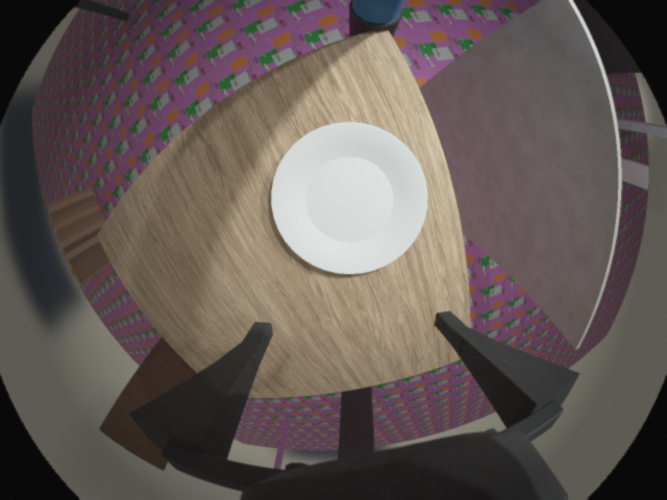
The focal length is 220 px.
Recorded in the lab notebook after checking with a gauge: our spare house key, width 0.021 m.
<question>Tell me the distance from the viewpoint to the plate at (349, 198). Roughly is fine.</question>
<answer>about 0.36 m</answer>
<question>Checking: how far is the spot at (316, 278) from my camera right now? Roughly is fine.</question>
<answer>about 0.44 m</answer>
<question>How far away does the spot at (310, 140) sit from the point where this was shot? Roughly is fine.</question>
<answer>about 0.31 m</answer>
